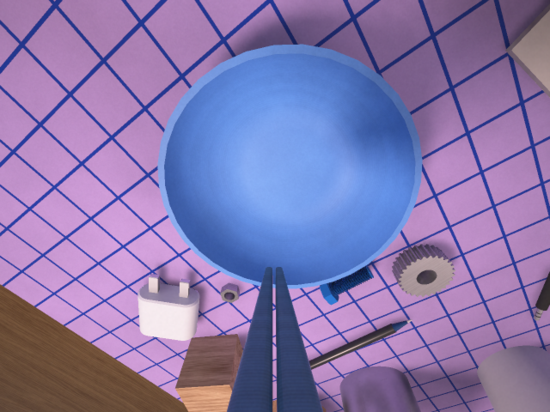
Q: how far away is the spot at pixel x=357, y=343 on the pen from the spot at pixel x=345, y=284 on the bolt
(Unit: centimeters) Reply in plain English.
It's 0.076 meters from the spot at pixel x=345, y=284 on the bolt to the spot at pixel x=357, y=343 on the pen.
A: I get 7.6 centimeters.
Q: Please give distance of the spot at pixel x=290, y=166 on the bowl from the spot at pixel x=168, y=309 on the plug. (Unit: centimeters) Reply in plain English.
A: 13.6 centimeters
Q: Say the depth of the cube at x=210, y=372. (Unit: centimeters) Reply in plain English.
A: 20.7 centimeters from the camera.
